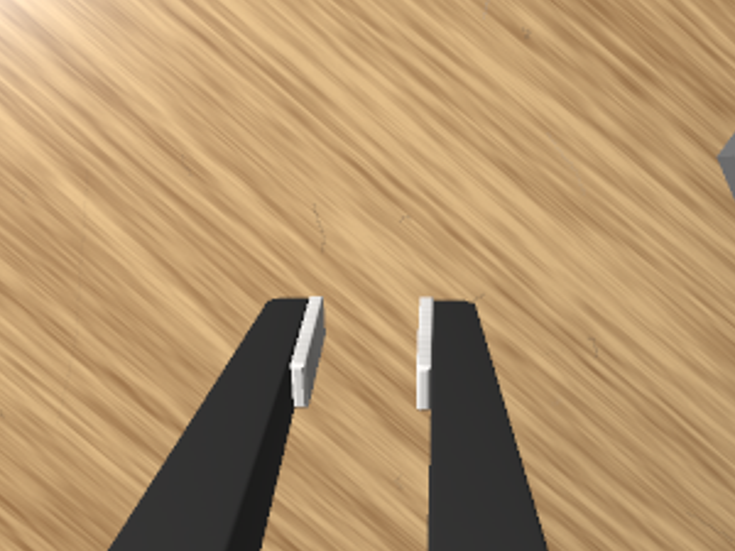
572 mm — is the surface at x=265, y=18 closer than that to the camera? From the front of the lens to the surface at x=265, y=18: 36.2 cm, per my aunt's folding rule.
Yes.
